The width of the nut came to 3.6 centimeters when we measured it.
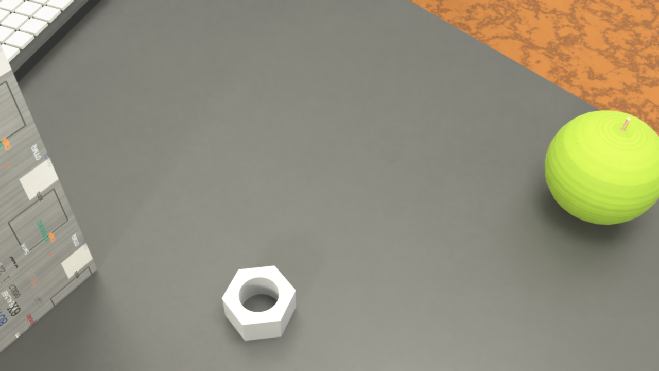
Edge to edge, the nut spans 3.6 centimeters.
